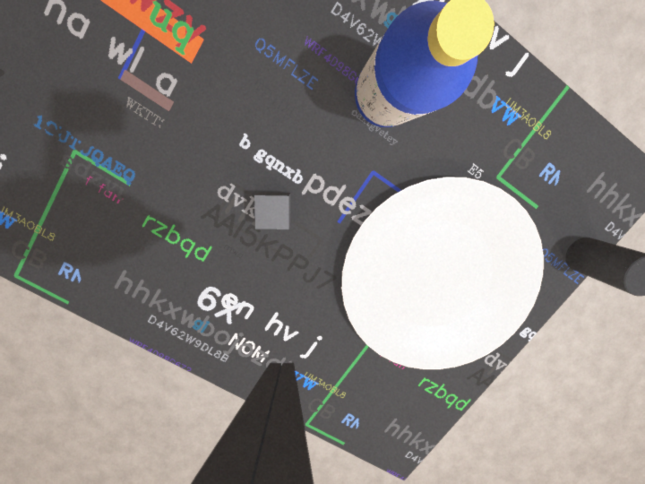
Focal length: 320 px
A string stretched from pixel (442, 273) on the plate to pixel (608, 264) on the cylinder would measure 161 millimetres.
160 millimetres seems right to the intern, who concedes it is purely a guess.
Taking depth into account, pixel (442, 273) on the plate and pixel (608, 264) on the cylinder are 161 millimetres apart.
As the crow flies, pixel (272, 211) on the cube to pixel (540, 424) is 1637 millimetres.
